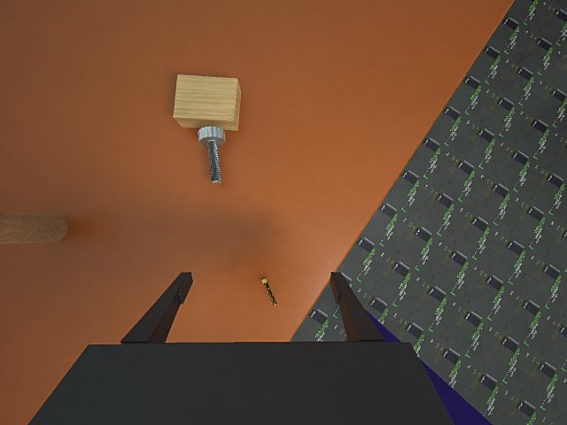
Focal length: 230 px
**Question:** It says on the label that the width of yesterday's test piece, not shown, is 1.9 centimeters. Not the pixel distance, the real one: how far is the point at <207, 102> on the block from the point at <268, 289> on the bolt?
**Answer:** Around 17.9 centimeters

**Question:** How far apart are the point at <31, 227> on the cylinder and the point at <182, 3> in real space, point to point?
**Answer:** Around 25.6 centimeters

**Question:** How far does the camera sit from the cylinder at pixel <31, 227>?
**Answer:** Around 18.6 centimeters

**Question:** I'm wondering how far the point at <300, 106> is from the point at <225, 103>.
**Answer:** Around 7.4 centimeters

